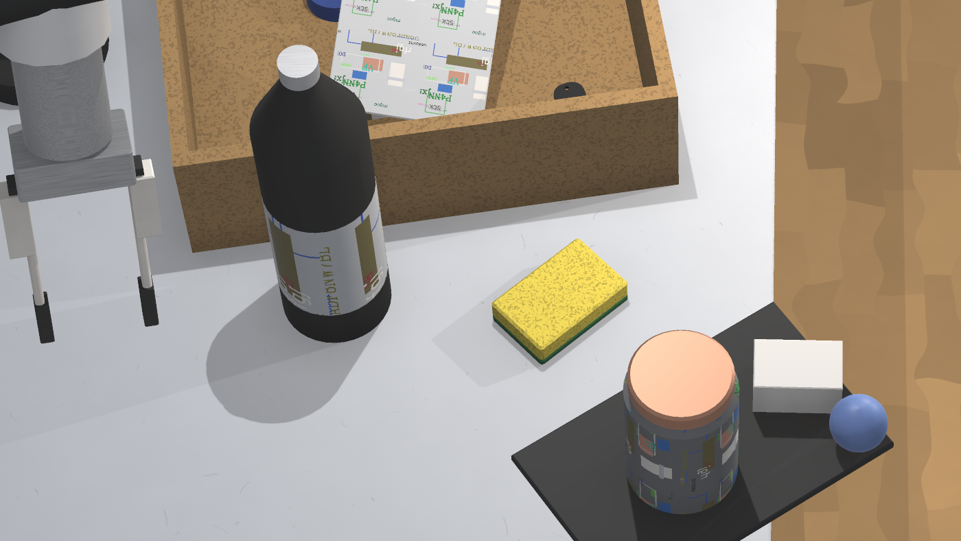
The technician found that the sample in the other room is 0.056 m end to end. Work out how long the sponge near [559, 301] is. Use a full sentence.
The overall length of the sponge near [559, 301] works out to 0.1 m.
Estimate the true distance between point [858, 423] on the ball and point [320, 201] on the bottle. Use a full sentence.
Going straight from point [858, 423] on the ball to point [320, 201] on the bottle covers 0.47 m.
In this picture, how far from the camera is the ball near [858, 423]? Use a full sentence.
The distance from the camera to the ball near [858, 423] is 2.2 m.
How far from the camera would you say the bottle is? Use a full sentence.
The z-distance from the camera to the bottle is 2.43 m.
